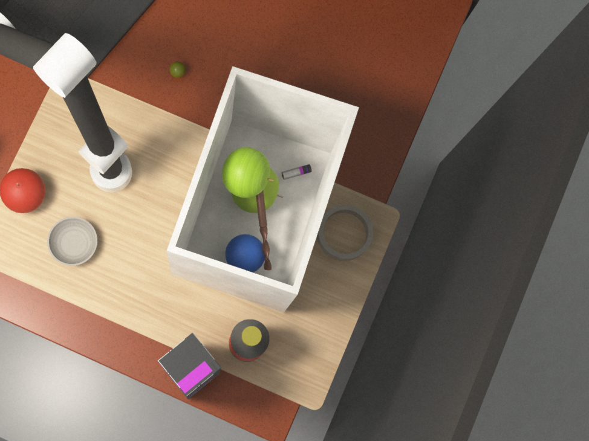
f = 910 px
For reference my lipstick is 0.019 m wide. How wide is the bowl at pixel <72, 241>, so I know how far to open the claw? 0.08 m
